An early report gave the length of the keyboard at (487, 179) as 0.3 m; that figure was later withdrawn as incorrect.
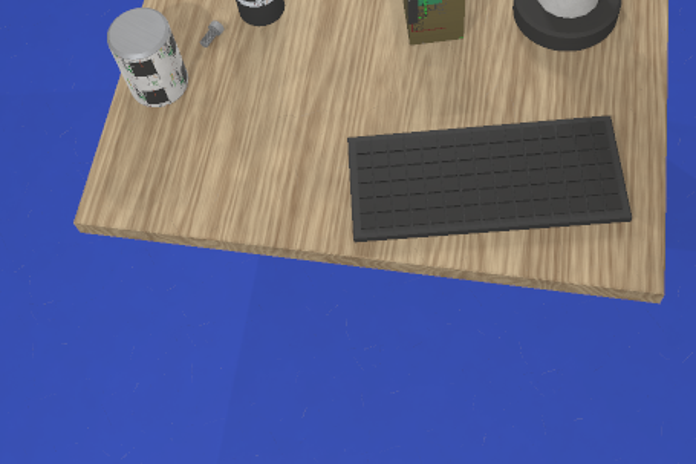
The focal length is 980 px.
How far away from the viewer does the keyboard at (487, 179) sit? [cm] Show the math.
Real size ≈ 29.9 cm
Endpoints: (351, 190), (621, 168)
Size in the image = √((621 - 351)² + (190 - 168)²) = 271 px
Distance from the camera = focal length × real size / size in the image = 980 × 29.9 / 271 = 108.1 cm
